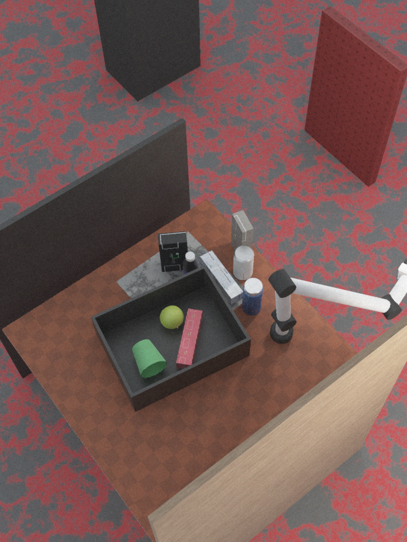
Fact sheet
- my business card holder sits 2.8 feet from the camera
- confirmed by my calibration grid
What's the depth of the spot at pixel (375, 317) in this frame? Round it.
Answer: Approx. 10 feet.
